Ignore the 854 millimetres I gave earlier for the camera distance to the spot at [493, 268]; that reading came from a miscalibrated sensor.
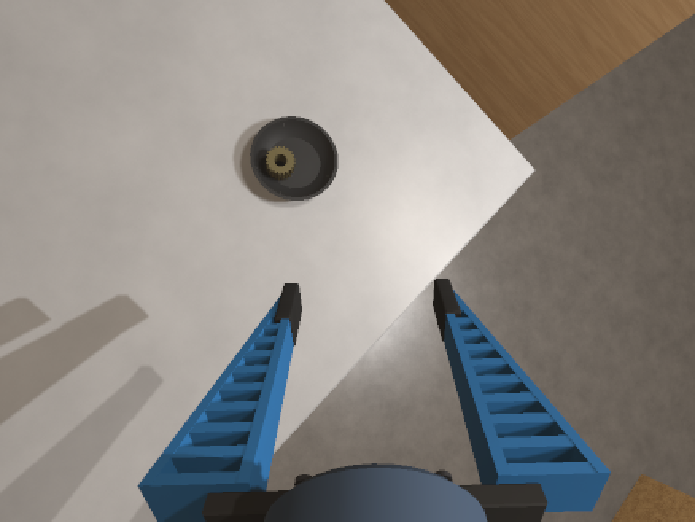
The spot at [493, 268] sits 1191 millimetres from the camera.
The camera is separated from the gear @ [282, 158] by 360 millimetres.
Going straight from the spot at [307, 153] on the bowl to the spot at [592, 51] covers 528 millimetres.
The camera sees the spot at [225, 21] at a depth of 378 millimetres.
